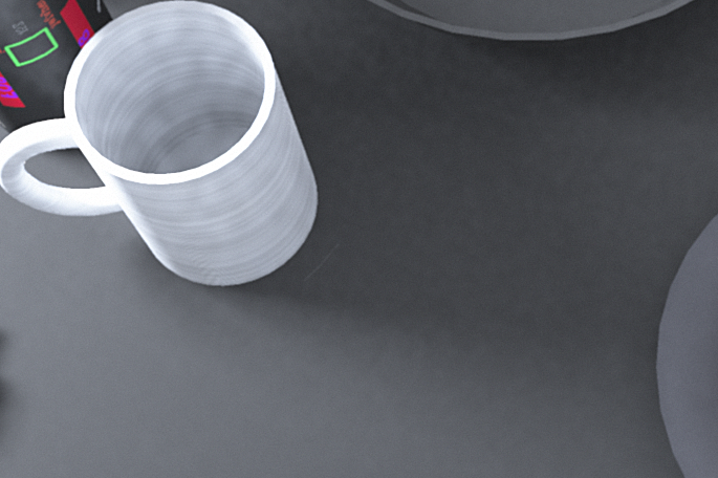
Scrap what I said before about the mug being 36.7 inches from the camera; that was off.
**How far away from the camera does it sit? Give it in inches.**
around 20.8 inches

